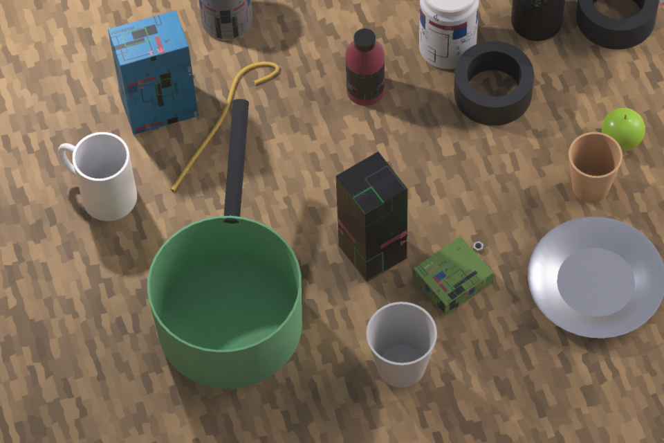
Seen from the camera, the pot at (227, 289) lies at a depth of 9.9 ft.
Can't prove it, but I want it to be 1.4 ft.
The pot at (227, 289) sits 9.9 ft from the camera.
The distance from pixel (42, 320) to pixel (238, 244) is 0.9 ft.
